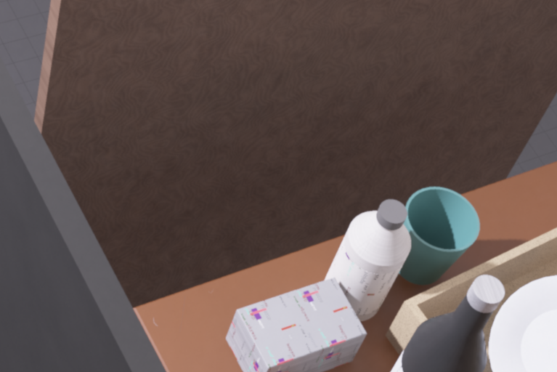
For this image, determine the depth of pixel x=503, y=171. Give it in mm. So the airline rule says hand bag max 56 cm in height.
2439 millimetres.

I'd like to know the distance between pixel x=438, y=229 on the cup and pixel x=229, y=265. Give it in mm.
565 millimetres.

